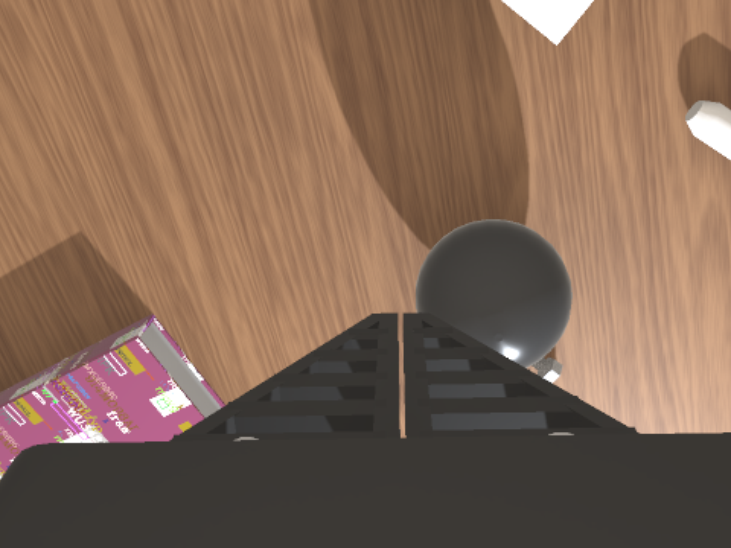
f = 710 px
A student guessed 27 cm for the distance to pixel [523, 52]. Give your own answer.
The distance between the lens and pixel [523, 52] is 24.8 cm.
